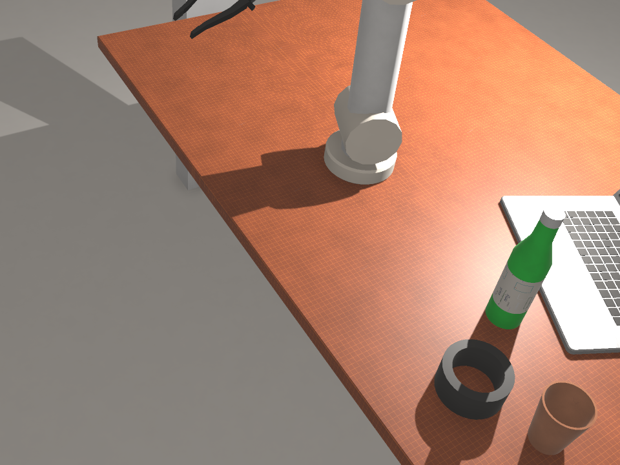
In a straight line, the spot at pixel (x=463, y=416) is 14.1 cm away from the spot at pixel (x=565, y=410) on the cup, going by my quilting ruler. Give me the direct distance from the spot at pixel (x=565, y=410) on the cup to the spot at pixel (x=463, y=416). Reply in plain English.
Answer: Measured in 3D, the distance from the spot at pixel (x=565, y=410) on the cup to the spot at pixel (x=463, y=416) is 14.1 cm.
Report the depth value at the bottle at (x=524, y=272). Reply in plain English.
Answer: Along the camera's viewing axis, the bottle at (x=524, y=272) is 105.5 cm out.
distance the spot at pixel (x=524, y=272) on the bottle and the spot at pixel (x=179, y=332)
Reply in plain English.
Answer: Between the spot at pixel (x=524, y=272) on the bottle and the spot at pixel (x=179, y=332), the distance is 130.1 cm.
